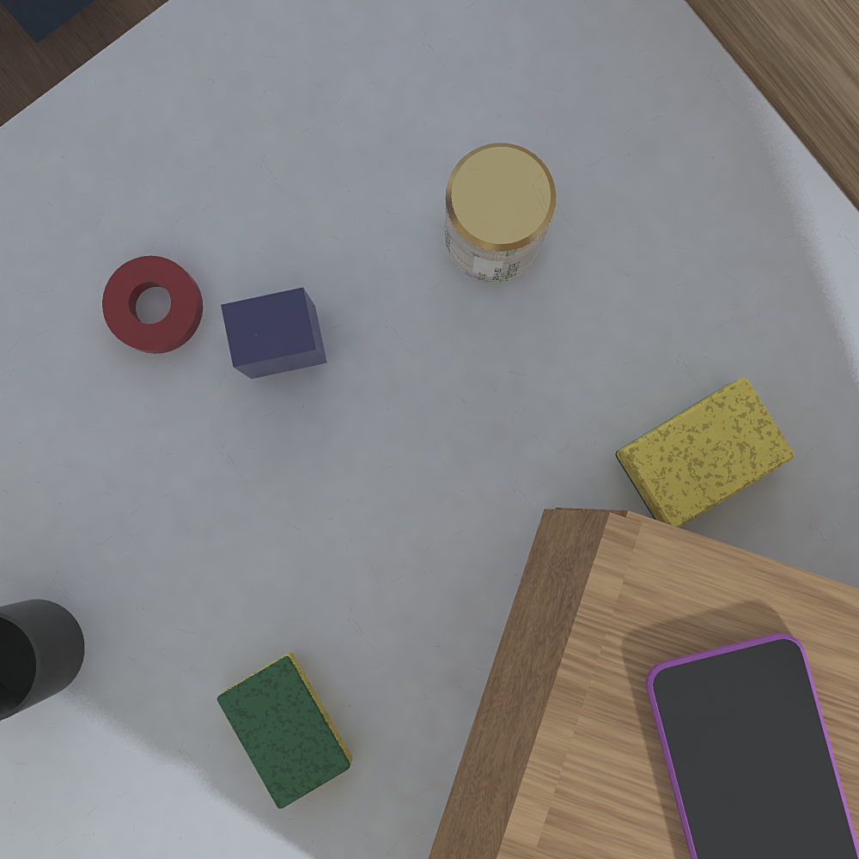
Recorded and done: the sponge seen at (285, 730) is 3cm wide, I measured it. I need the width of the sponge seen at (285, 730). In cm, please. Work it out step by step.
Physical span = 3.0 cm (as stated)
There's nothing to calculate: the width is 3.0 cm.
